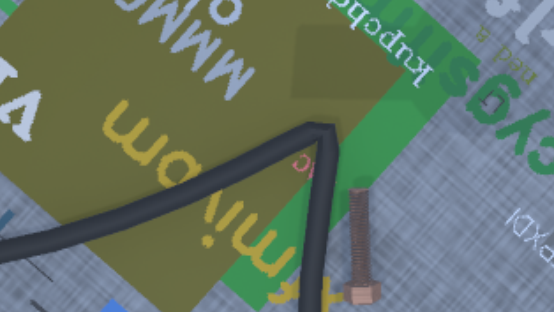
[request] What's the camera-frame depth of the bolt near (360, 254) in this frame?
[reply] In camera coordinates, the bolt near (360, 254) has a depth of 21.7 centimeters.
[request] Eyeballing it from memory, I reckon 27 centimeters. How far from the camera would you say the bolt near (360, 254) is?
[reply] Measured from the camera, the bolt near (360, 254) is 21.7 centimeters away.
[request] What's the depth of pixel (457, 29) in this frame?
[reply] The distance from the camera to pixel (457, 29) is 21.6 centimeters.
